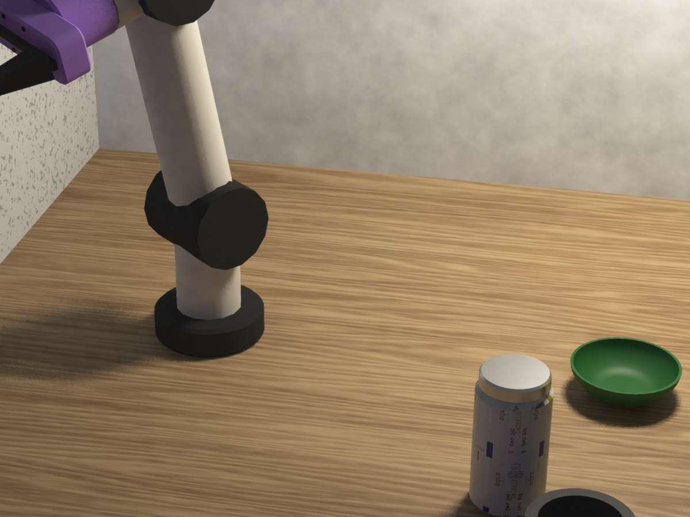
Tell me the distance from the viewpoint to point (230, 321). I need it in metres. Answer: 1.71 metres
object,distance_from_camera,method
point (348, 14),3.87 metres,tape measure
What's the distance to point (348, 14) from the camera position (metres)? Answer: 3.87 metres
